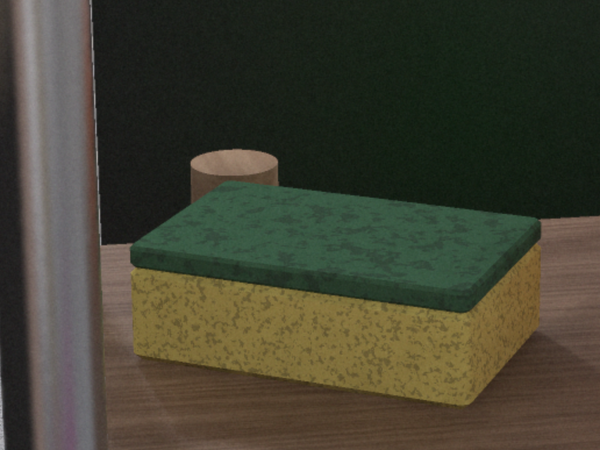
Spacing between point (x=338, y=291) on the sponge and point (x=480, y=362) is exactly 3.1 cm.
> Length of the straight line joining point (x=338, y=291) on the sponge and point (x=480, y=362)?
3.1 cm.
